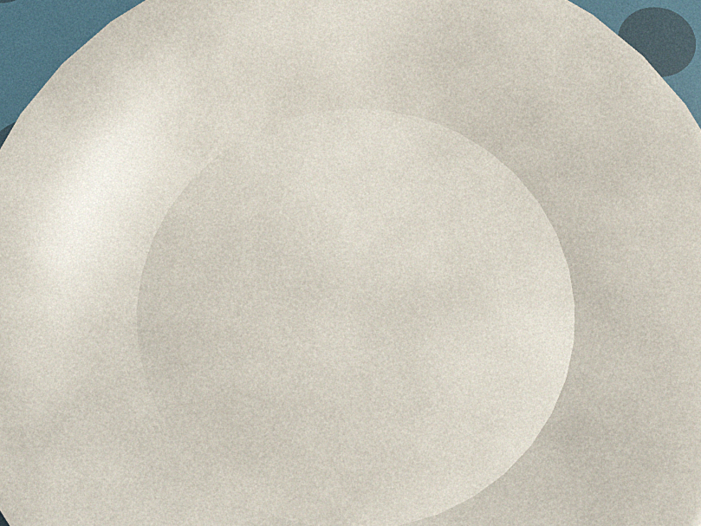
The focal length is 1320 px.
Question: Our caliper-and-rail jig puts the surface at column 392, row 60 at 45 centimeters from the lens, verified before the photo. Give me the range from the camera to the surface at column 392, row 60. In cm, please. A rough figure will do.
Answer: 45 centimeters

